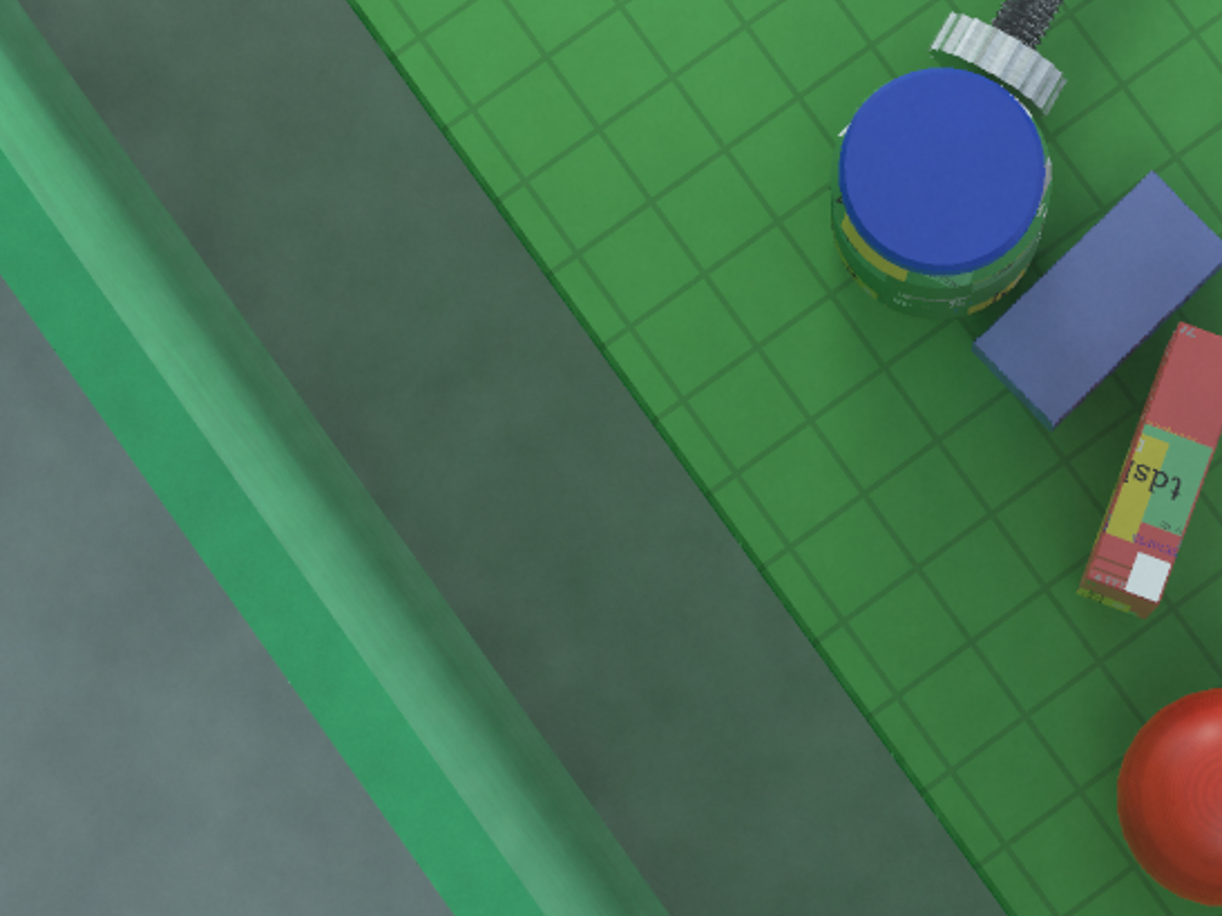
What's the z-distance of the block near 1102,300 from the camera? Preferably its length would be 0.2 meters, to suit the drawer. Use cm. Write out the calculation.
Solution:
Real span ≈ 8.9 cm
Edges: (1011, 388), (1192, 213)
Apparent span = √((1192 − 1011)² + (388 − 213)²) = 252 px
Focal length ≈ 4710 px
Depth = focal length × real span / apparent span = 4710 × 8.9 / 252 = 166.3 cm
